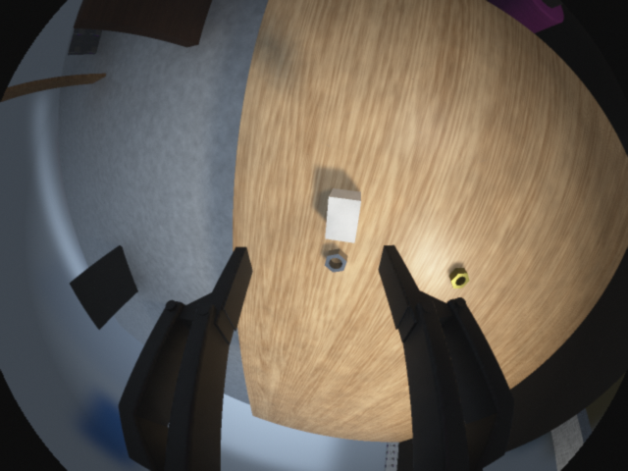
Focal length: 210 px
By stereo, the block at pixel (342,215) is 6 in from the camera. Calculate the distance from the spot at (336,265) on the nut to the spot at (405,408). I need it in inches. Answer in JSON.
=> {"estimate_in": 18.2}
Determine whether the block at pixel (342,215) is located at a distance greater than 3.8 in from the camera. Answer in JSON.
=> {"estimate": true}
